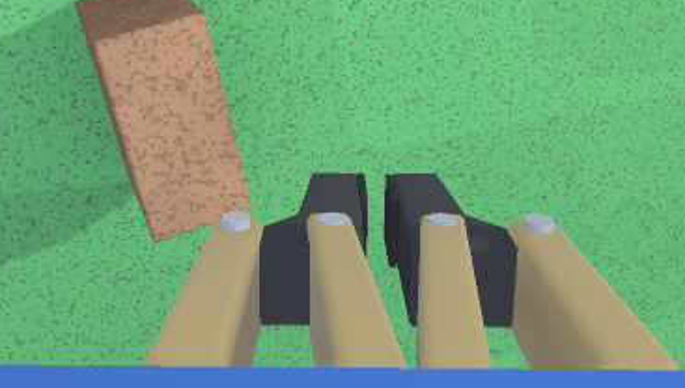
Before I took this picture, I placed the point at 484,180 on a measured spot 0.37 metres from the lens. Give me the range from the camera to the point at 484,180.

0.37 metres

